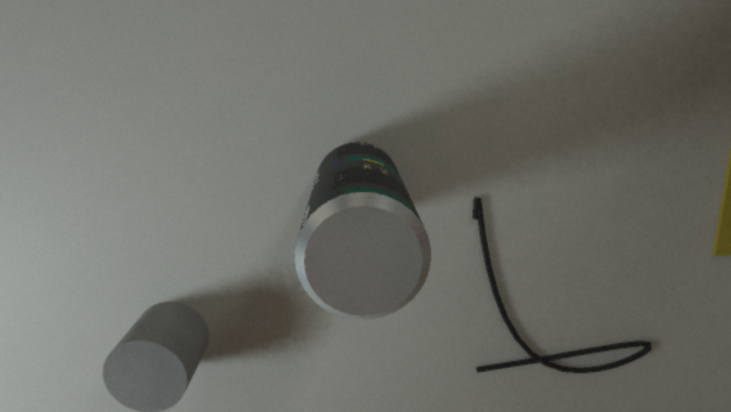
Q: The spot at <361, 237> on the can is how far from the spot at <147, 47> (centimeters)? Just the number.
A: 19.7
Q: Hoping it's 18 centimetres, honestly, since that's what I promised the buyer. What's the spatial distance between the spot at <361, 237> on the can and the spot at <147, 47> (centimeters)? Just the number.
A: 19.7
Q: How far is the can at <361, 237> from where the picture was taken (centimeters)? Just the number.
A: 18
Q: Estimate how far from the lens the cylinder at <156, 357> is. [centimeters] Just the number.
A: 28.6
